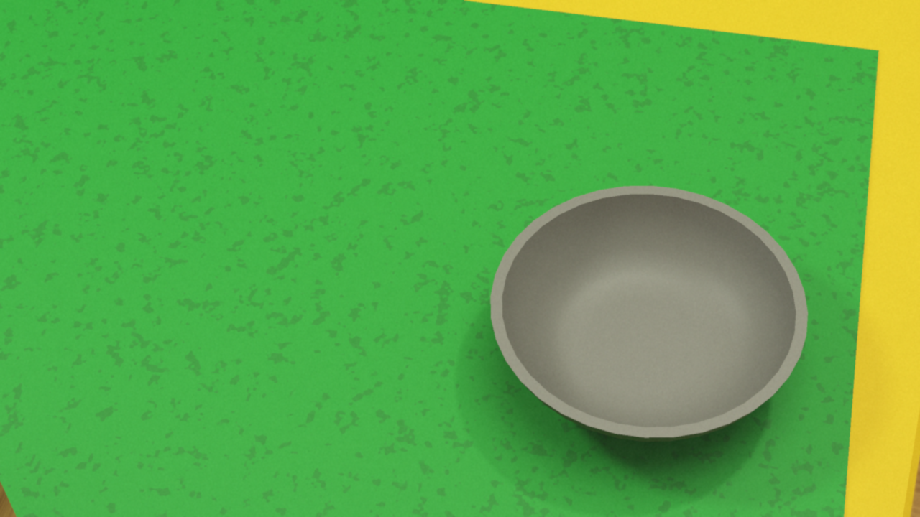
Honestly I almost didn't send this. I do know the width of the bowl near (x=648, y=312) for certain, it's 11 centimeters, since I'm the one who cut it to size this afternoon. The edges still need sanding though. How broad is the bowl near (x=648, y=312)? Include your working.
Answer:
True size ≈ 11.0 cm (given)
There's nothing to calculate: the width is 11.0 cm.
